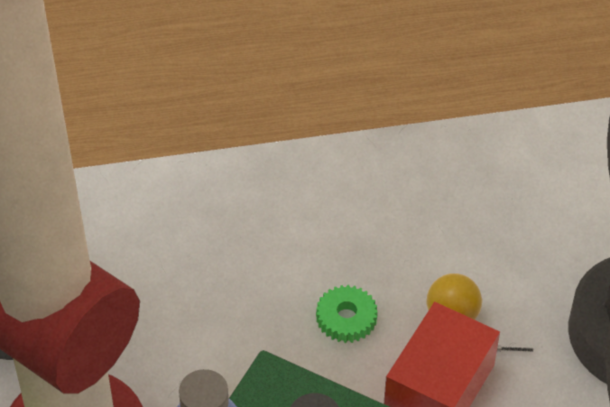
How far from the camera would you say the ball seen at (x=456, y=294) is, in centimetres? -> ~112.9 cm
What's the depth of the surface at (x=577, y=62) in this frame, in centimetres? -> ~237.8 cm
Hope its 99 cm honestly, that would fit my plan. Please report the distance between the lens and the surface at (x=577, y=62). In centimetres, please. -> ~237.8 cm
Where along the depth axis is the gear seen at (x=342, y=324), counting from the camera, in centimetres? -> ~114.6 cm
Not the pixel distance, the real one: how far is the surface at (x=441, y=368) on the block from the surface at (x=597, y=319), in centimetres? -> ~12.2 cm
